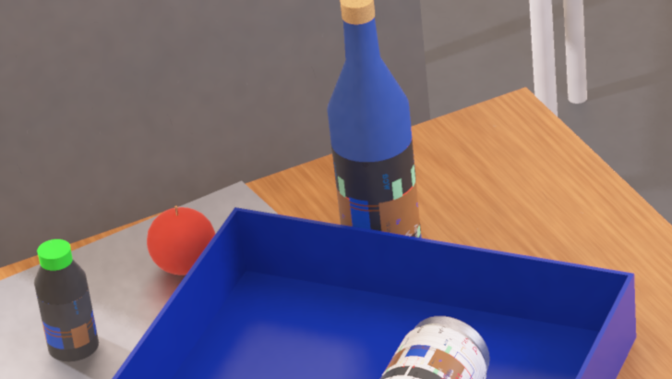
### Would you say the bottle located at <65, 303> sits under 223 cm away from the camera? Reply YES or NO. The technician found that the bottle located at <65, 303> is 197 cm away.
YES

